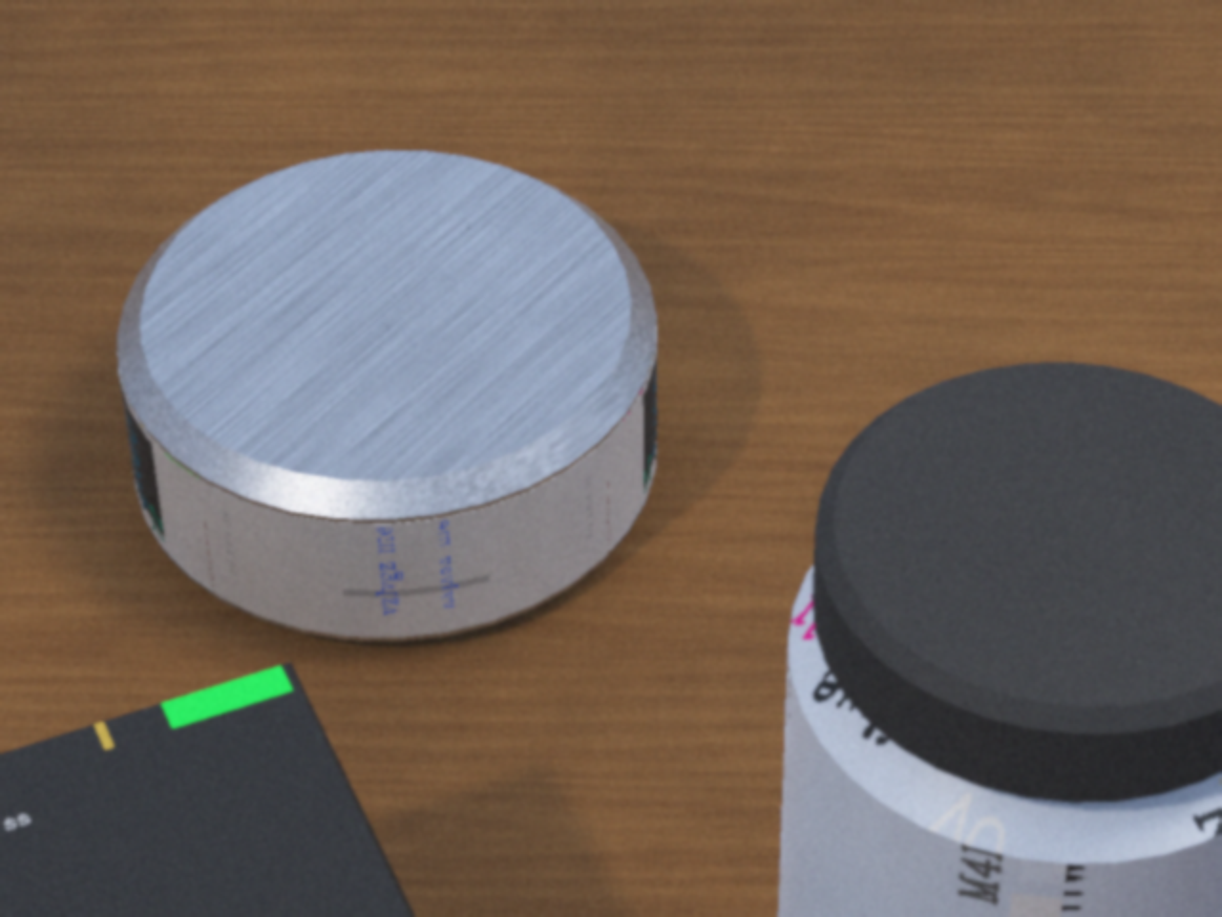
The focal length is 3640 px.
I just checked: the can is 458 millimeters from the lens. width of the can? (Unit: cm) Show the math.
Distance from the camera = 45.8 cm (your figure)
Opposite edges: (123, 396), (655, 396)
Size in pixels = 655 - 123 = 532 px
Physical size = distance from the camera * size in pixels / focal length = 45.8 * 532 / 3640 = 6.7 cm
